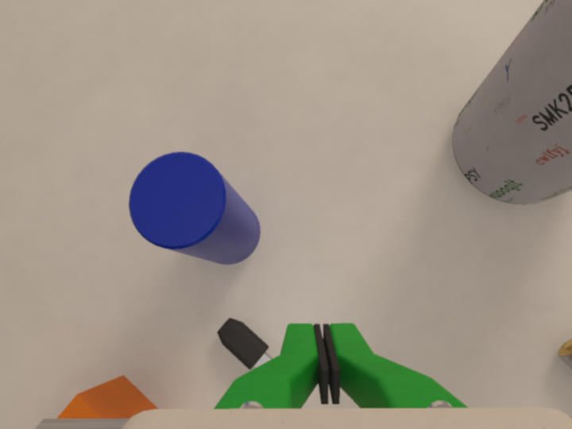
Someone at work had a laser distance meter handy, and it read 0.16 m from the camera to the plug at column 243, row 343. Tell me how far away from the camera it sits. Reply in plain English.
0.16 m.
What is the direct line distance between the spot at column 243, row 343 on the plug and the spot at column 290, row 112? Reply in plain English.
It comes to 0.1 m.
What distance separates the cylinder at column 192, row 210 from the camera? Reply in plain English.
Depth: 0.11 m.
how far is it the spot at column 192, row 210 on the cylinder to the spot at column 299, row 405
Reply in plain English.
Straight line: 0.06 m.
